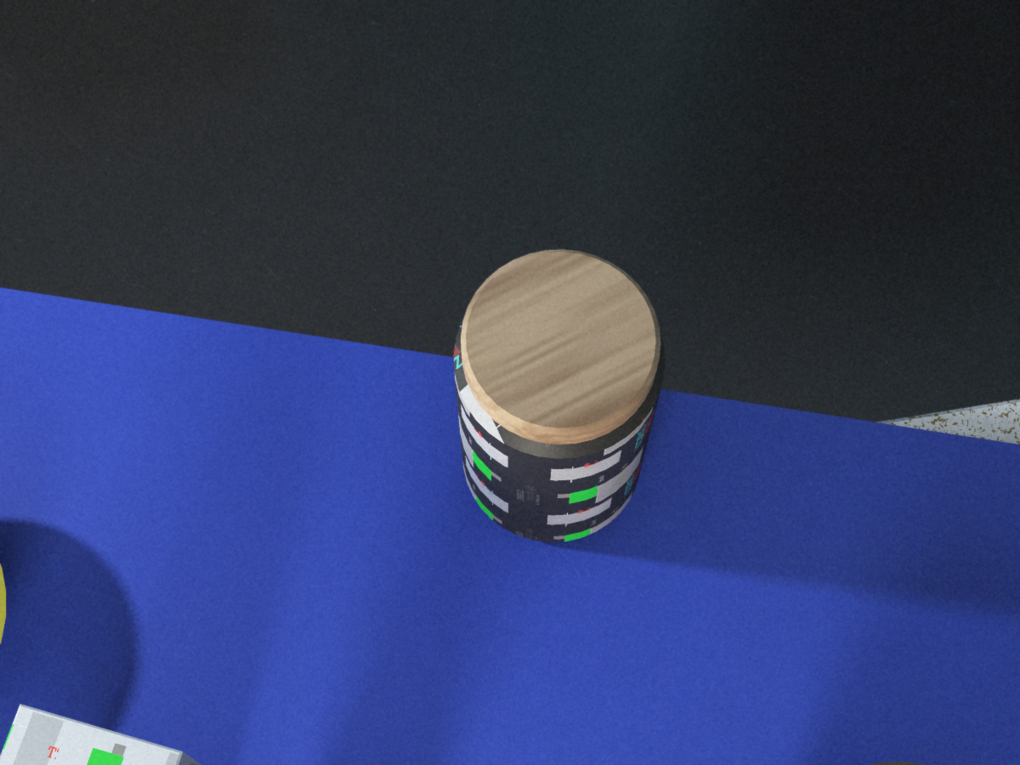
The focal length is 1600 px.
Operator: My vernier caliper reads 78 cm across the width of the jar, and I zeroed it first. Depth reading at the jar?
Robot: roughly 589 mm
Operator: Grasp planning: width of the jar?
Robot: That 78 cm doesn't fit this picture. I'd estimate 78 mm.
